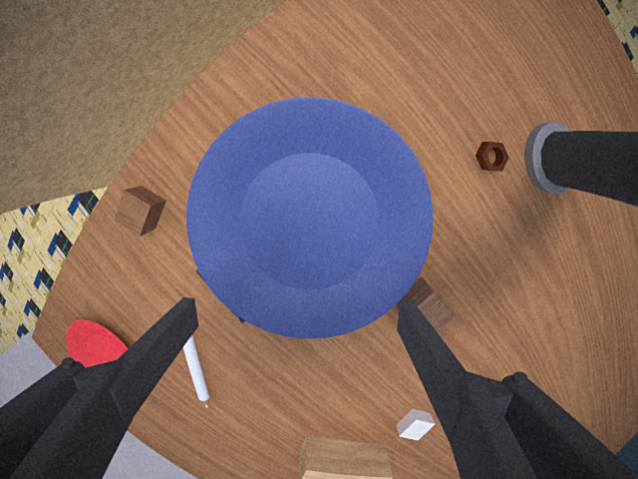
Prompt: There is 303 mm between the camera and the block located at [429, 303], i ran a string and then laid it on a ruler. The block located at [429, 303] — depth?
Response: Based on your figure, 303 mm.

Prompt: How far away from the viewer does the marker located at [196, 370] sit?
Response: Depth: 359 mm.

